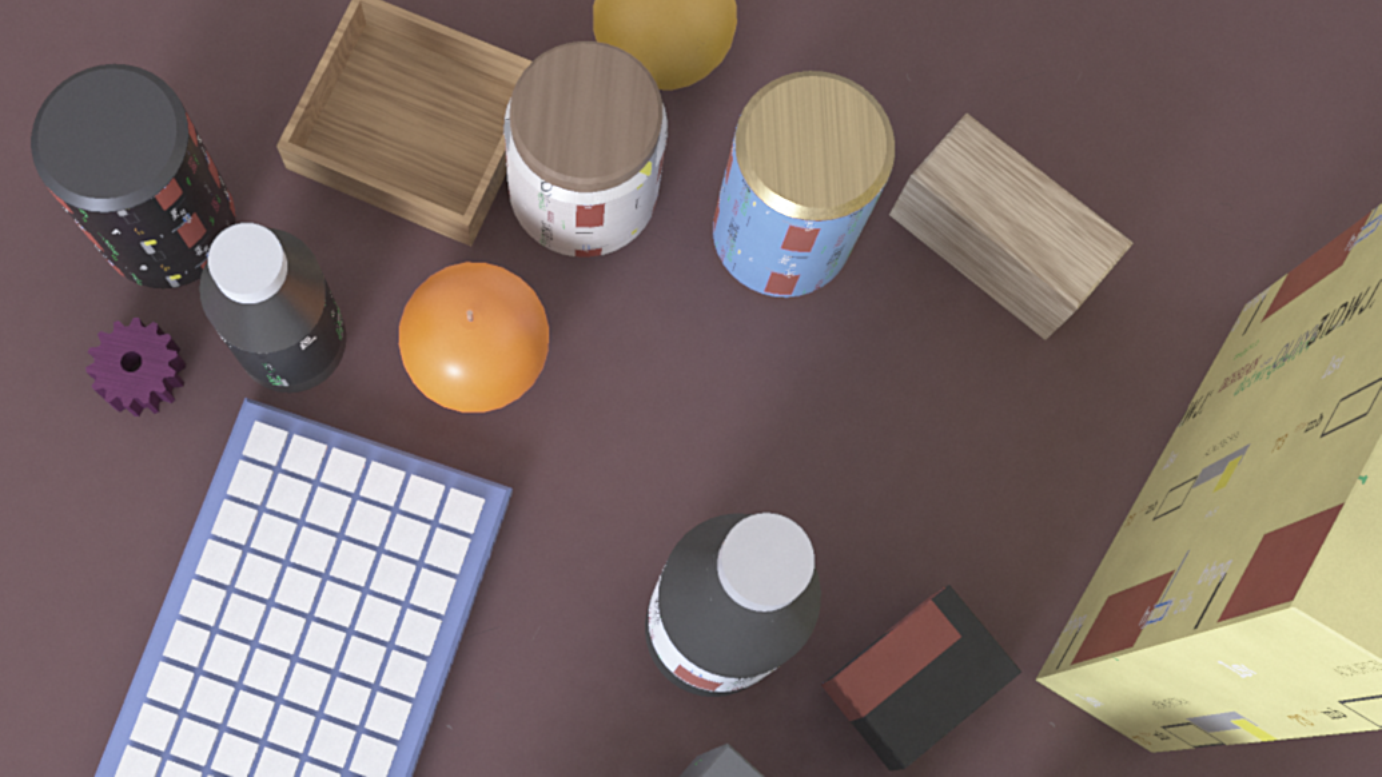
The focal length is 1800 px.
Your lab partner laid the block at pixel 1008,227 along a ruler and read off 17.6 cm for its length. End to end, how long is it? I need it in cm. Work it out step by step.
True size = 17.6 cm (given)
There's nothing to calculate: the length is 17.6 cm.
